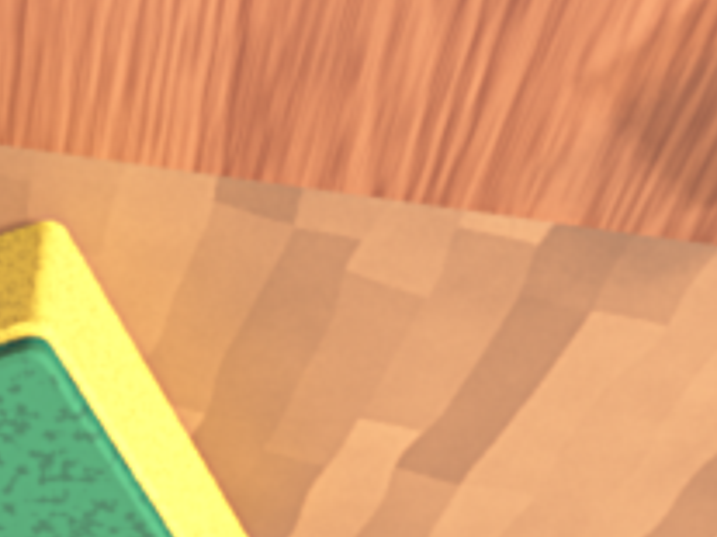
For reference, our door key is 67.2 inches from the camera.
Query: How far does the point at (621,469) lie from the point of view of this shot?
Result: Roughly 12 inches
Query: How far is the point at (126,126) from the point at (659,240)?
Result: Roughly 3.9 inches
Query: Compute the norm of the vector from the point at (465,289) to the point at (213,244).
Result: Roughly 1.9 inches
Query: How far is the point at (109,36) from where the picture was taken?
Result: Roughly 9 inches
